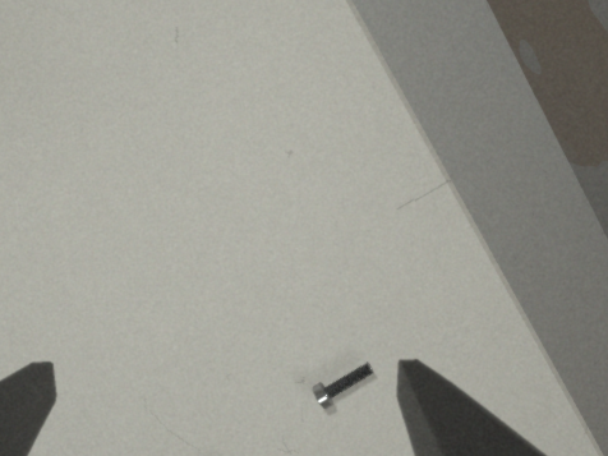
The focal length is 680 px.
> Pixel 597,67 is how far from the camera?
80.3 centimetres
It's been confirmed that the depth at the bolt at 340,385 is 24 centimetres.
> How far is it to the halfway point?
12 centimetres
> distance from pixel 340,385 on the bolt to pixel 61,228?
11.1 centimetres
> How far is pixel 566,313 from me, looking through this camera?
114 centimetres
